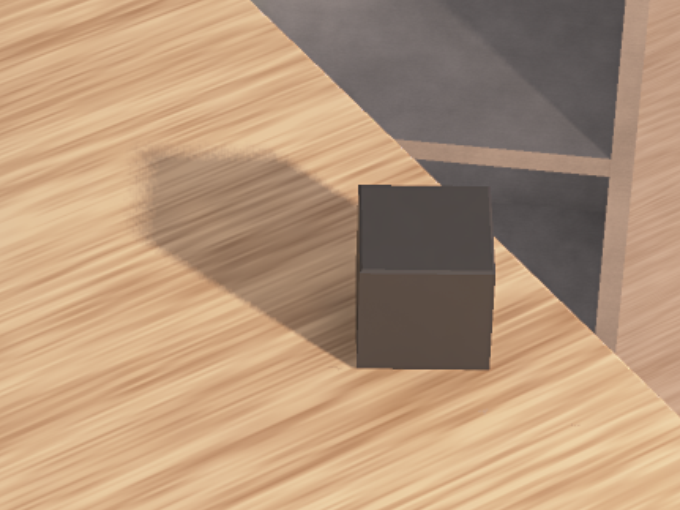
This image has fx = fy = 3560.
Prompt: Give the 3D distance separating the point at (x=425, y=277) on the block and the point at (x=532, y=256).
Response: 45.2 inches

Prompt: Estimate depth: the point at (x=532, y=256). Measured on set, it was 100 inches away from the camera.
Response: 100 inches

